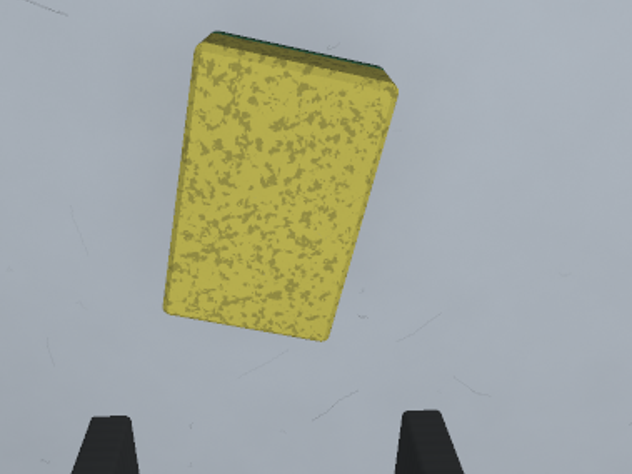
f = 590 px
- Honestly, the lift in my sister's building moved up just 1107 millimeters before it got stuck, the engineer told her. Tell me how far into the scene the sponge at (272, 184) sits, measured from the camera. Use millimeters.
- 176 millimeters
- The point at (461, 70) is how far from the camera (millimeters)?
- 196 millimeters
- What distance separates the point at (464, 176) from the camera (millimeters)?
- 211 millimeters
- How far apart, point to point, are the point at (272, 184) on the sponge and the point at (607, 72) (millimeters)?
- 115 millimeters
